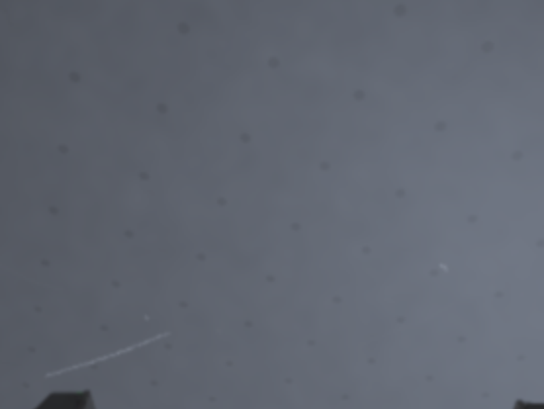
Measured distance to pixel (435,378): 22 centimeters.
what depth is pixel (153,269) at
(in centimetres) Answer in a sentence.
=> That's 20.1cm.
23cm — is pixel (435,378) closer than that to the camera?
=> yes
